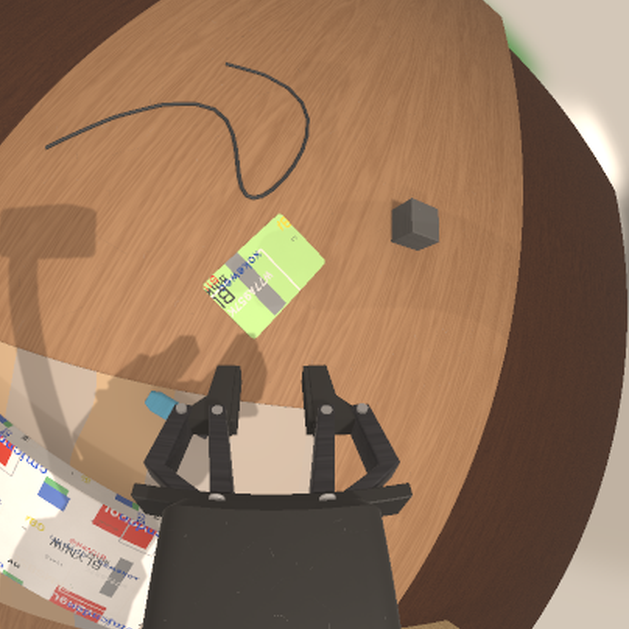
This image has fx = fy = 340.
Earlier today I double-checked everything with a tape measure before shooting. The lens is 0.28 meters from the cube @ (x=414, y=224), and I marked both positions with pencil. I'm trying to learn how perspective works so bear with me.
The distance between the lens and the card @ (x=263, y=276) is 0.25 meters.
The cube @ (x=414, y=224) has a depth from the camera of 0.28 meters.
